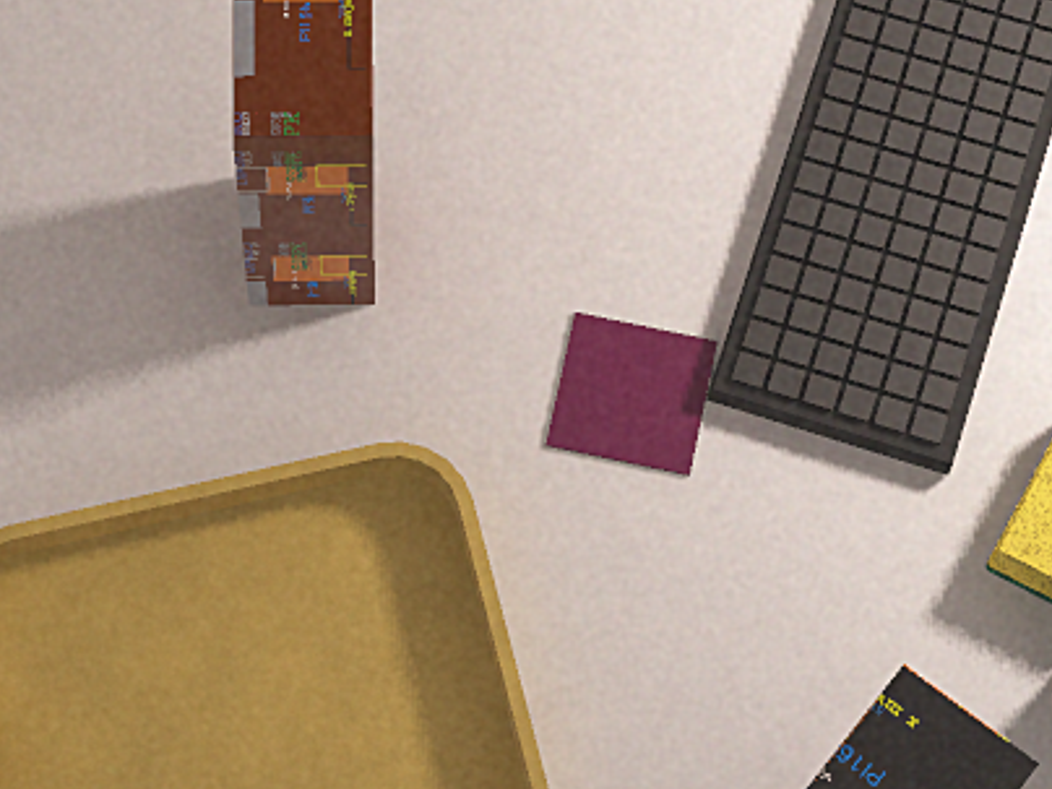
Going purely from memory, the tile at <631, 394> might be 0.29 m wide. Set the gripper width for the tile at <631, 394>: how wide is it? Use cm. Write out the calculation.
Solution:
Distance from the camera ≈ 166.9 cm
Endpoints: (562, 379), (702, 408)
Size in pixels = √((702 − 562)² + (408 − 379)²) = 143 px
Focal length ≈ 3230 px
Actual size = distance from the camera × size in pixels ÷ focal length = 166.9 × 143 ÷ 3230 = 7.4 cm
